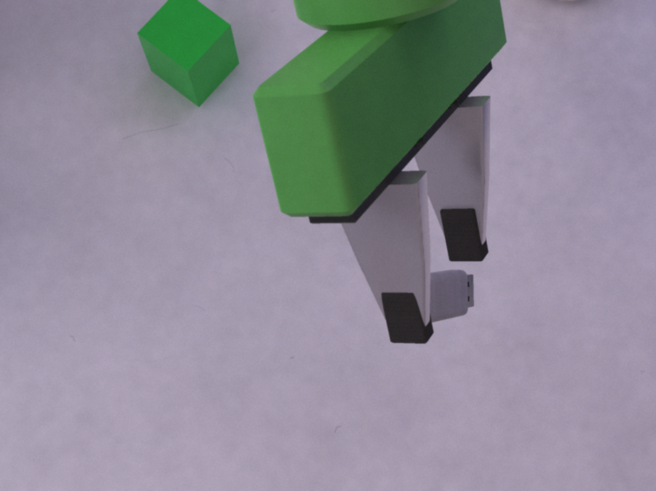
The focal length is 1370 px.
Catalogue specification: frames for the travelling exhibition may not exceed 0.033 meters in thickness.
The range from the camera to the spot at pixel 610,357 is 0.766 meters.
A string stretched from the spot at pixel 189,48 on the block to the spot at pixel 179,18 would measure 0.02 meters.
